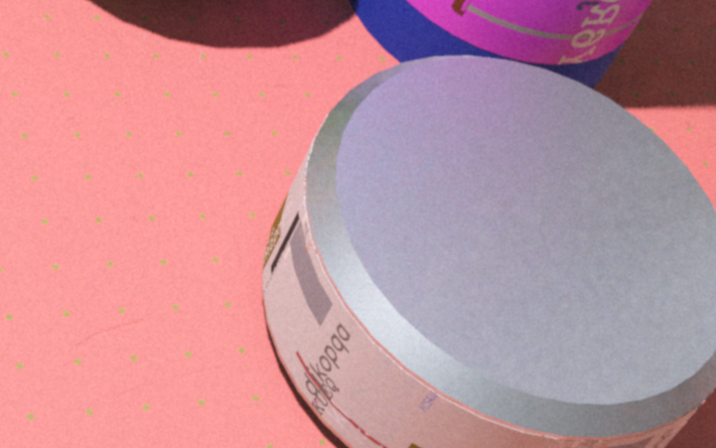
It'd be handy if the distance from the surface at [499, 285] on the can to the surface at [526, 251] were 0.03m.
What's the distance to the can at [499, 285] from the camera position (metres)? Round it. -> I'd say 0.31m.
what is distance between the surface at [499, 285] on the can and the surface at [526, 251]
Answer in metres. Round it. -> Roughly 0.01m in a straight line.
